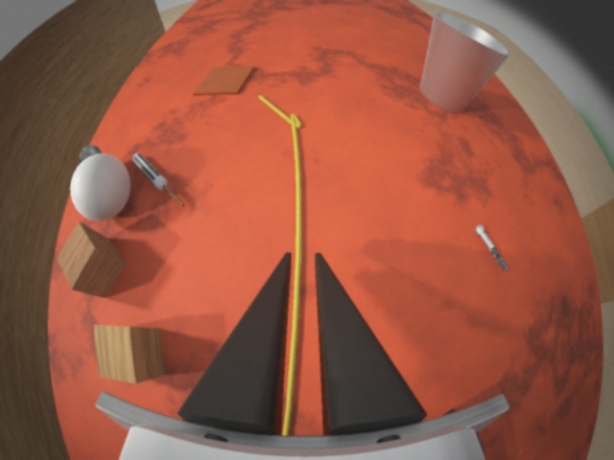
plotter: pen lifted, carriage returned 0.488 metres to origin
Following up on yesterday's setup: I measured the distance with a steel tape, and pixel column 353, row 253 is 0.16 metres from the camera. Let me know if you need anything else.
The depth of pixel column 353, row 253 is 0.16 metres.
